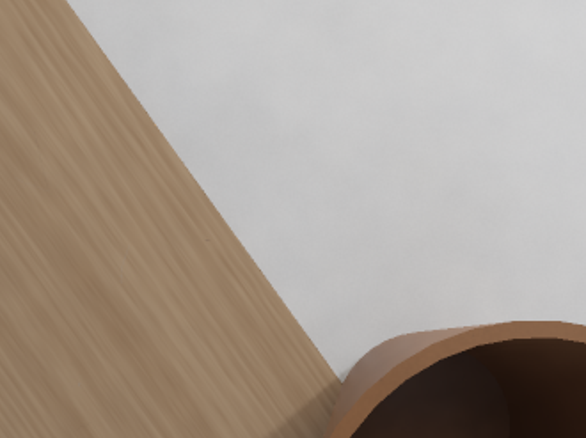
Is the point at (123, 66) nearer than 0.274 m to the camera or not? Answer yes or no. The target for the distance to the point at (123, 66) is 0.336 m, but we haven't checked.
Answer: yes
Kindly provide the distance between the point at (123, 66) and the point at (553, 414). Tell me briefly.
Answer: They're about 0.169 m apart.
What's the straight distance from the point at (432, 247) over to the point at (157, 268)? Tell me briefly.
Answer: Straight line: 0.09 m.
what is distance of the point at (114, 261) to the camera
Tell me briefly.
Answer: It's about 0.226 m away.
